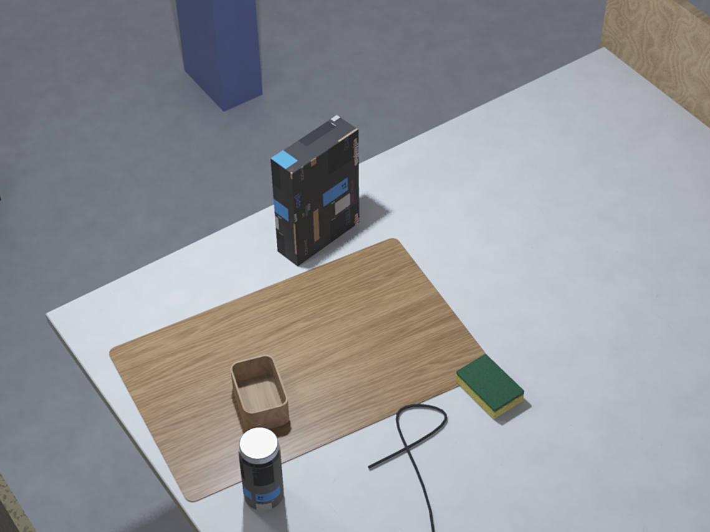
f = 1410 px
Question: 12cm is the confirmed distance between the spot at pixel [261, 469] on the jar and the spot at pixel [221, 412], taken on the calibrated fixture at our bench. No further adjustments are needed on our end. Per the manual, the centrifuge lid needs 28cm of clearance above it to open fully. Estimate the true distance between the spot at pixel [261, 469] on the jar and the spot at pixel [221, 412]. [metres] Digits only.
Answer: 0.12

